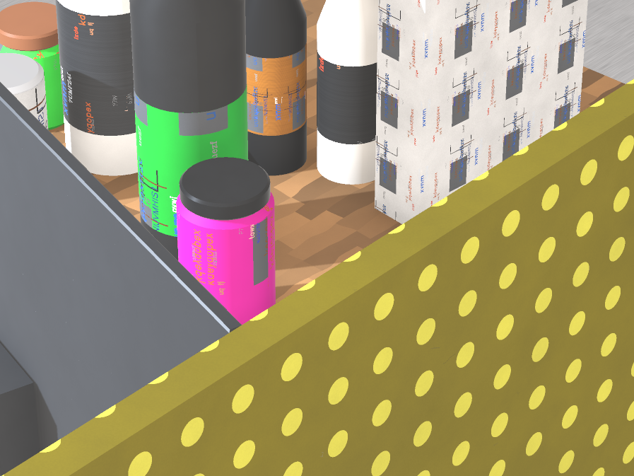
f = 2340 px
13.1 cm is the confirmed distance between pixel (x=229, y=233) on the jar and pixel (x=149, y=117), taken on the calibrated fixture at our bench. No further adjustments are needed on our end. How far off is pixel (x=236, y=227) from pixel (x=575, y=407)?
54.4 cm

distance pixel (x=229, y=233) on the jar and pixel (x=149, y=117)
13.1 cm

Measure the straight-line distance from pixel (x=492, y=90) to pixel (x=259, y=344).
95.1 cm

